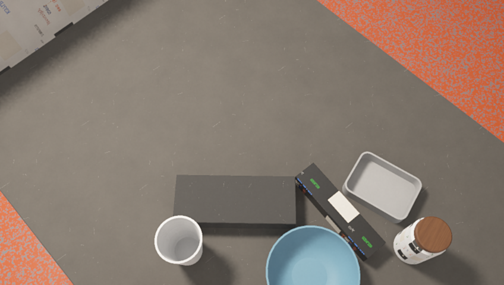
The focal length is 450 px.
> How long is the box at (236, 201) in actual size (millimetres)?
It's about 223 millimetres long.
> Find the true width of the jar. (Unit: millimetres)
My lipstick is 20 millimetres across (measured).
Approximately 61 millimetres.
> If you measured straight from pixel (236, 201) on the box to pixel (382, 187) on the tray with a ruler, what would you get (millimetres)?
Roughly 287 millimetres.
